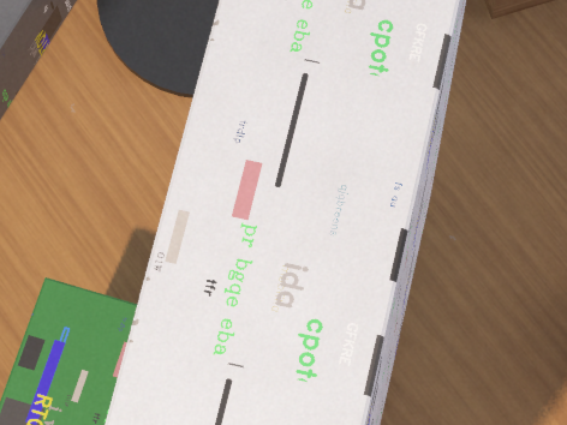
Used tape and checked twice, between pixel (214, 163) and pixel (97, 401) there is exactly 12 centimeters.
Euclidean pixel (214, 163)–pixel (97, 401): 12 centimeters
